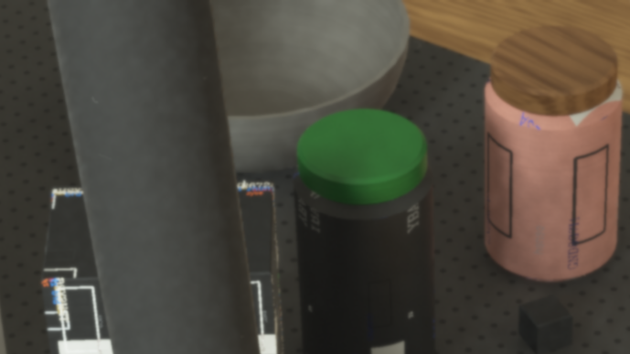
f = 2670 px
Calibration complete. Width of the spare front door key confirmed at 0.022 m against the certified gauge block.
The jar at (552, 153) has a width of 0.07 m.
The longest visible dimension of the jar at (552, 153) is 0.13 m.
